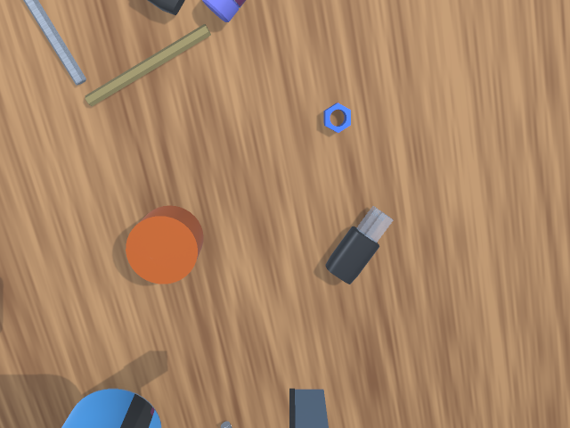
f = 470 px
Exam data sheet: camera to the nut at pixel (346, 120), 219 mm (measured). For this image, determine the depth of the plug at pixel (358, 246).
225 mm
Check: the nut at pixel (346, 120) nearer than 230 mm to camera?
Yes
